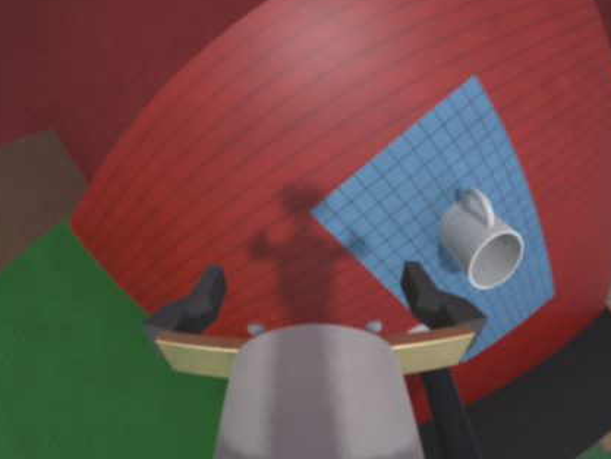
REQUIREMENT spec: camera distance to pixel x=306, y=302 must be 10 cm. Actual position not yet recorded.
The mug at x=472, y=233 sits 26 cm from the camera.
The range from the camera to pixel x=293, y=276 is 38 cm.
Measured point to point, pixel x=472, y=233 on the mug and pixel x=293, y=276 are 25 cm apart.
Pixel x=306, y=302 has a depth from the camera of 40 cm.
